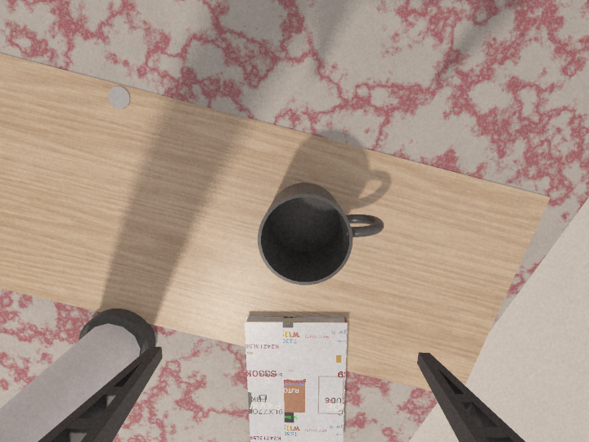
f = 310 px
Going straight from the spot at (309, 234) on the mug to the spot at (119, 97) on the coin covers 0.26 m.
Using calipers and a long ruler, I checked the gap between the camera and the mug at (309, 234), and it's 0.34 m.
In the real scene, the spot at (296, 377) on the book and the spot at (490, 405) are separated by 1.22 m, point to point.
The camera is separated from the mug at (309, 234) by 0.34 m.
